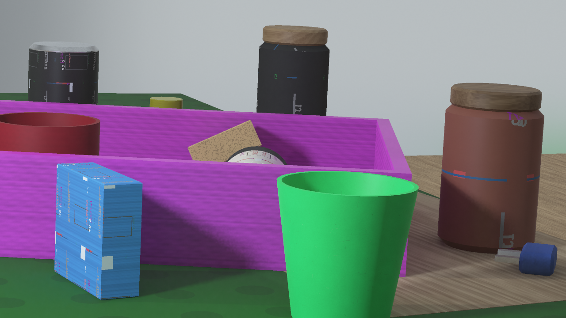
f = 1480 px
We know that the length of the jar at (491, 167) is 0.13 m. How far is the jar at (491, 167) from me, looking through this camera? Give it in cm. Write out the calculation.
True size ≈ 13.0 cm (your figure)
Edge pixels: (485, 253), (496, 83)
Apparent size = sqrt((496 - 485)^2 + (253 - 83)^2) = 170 px
Depth = focal length * true size / apparent size = 1480 * 13.0 / 170 = 113.2 cm
